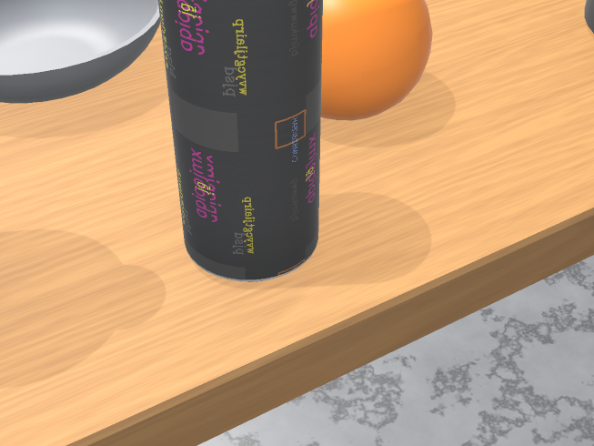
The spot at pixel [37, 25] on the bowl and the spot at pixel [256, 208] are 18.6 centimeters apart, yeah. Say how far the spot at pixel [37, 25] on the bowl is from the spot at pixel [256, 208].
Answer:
The answer is 18.6 centimeters.
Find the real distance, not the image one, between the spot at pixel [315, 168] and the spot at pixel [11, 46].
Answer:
Straight line: 17.9 centimeters.
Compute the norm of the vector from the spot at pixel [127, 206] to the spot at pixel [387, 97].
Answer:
I get 9.5 centimeters.
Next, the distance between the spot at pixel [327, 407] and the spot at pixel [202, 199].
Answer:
I get 66.7 centimeters.
